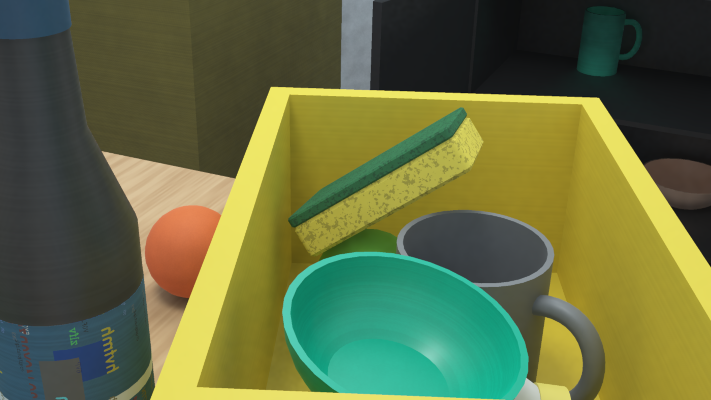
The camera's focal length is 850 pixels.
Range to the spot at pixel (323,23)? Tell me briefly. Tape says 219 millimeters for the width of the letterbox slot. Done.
The camera sees the spot at pixel (323,23) at a depth of 1751 millimeters.
